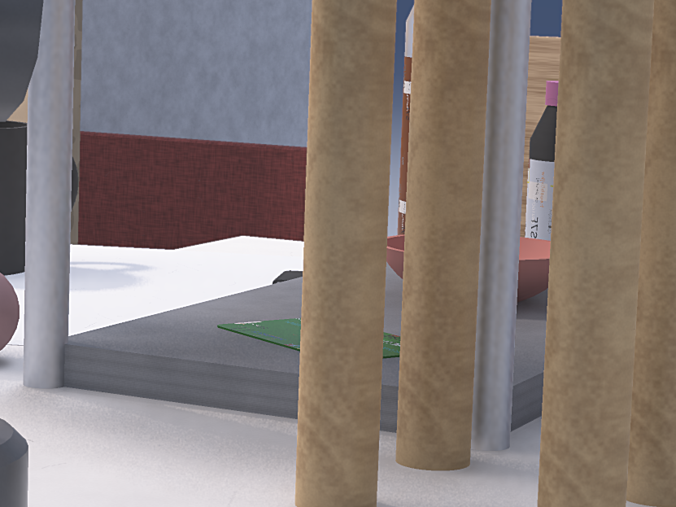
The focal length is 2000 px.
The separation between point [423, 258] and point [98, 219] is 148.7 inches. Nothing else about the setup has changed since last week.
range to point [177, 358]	29.1 inches
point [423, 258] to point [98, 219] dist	148.7 inches
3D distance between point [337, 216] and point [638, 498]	5.2 inches
